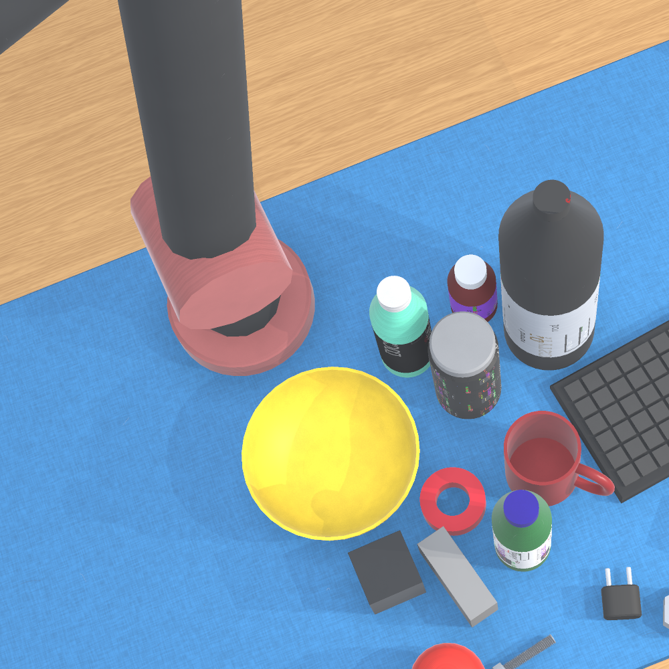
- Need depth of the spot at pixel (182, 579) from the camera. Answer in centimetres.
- The camera is 152.7cm from the spot at pixel (182, 579).
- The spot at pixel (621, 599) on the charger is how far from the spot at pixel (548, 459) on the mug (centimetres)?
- Just about 15cm.
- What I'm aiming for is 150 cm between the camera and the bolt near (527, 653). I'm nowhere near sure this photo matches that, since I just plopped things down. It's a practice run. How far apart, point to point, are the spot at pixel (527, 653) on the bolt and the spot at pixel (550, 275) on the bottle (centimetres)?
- About 36.1cm, straight-line.
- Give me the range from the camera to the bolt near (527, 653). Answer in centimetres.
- That's 145.4cm.
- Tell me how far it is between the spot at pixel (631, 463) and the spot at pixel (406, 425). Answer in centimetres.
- Close to 21.3cm.
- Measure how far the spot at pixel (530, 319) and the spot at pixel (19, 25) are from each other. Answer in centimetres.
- approx 60.7cm
